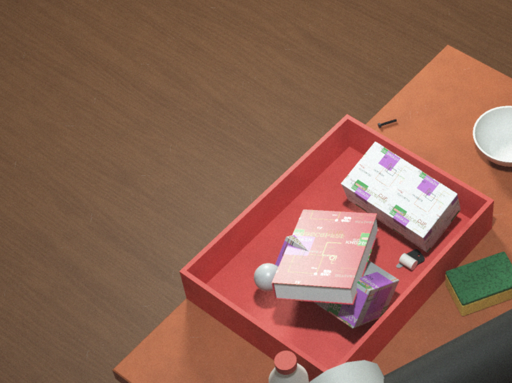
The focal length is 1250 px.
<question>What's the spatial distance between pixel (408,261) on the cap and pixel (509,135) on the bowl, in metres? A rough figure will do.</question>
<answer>They're about 0.3 m apart.</answer>
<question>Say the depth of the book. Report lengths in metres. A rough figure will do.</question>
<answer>It's 1.9 m away.</answer>
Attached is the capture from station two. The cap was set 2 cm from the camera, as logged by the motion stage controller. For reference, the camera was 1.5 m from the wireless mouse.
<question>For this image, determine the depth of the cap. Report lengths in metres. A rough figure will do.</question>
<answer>Roughly 2 m. The 2 cm figure must have the wrong number or unit.</answer>
